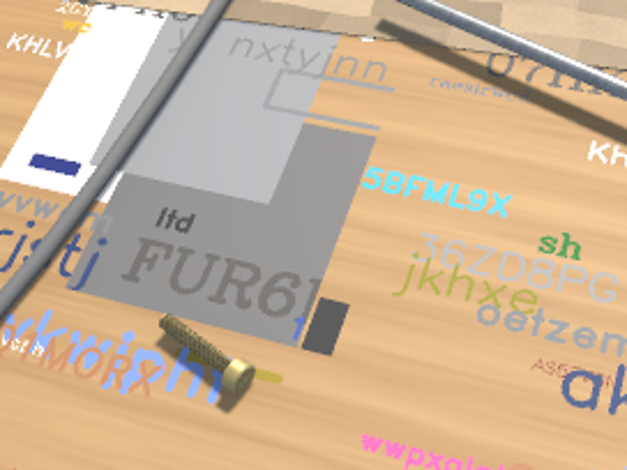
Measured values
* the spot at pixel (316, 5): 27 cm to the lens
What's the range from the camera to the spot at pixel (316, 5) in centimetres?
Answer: 27 cm
